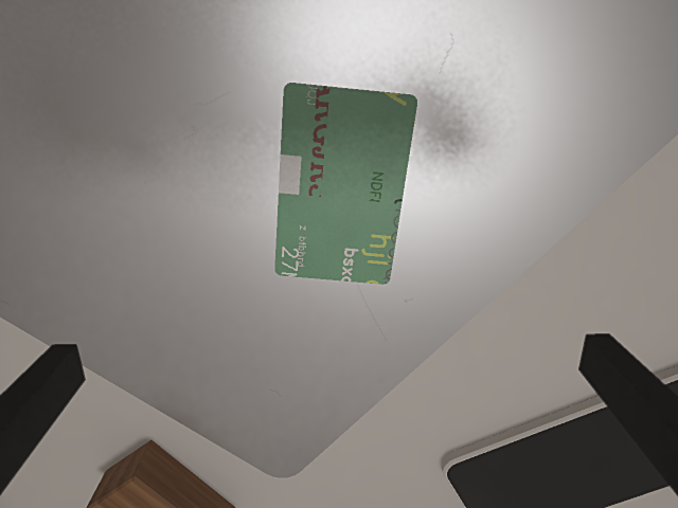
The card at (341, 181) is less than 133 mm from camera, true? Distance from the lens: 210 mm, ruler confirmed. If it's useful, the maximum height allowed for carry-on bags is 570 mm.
no
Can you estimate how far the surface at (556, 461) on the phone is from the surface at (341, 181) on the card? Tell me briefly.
Straight line: 192 mm.
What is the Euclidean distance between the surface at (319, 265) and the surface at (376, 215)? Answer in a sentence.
It comes to 35 mm.
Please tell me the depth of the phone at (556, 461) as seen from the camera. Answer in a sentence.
It's 266 mm away.
